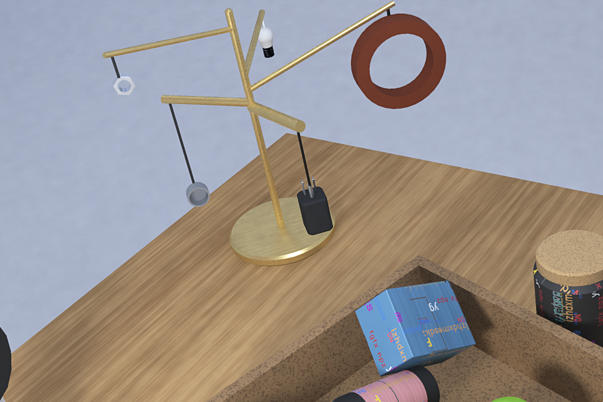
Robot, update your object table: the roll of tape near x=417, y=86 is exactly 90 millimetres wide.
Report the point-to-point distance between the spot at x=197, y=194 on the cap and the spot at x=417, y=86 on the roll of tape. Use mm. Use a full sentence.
A string stretched from the spot at x=197, y=194 on the cap to the spot at x=417, y=86 on the roll of tape would measure 262 mm.
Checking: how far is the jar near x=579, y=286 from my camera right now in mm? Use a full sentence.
The jar near x=579, y=286 has a depth from the camera of 710 mm.
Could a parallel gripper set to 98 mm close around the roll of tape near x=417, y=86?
Yes
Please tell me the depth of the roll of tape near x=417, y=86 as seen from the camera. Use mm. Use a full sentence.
The depth of the roll of tape near x=417, y=86 is 941 mm.
